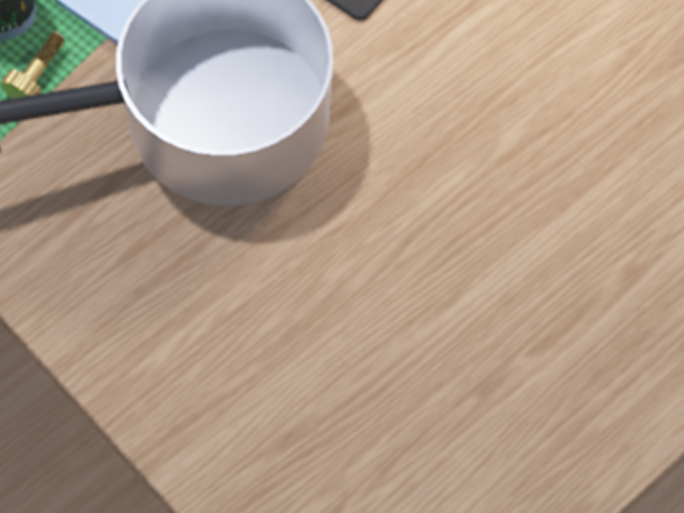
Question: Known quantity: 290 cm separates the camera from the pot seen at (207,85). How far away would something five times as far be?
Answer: That comes to 1450 cm.

